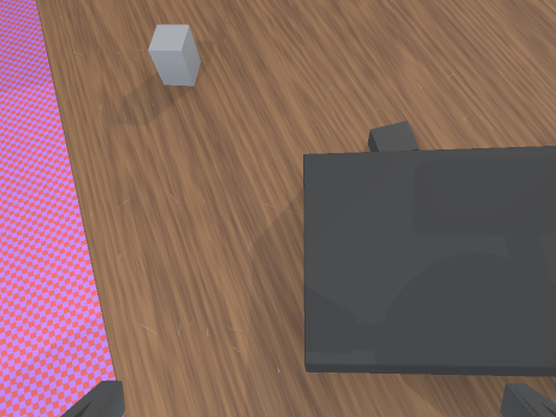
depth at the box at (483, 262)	0.229m
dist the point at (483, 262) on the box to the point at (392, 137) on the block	0.113m
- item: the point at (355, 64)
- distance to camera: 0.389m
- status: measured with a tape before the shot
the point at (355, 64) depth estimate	0.389m
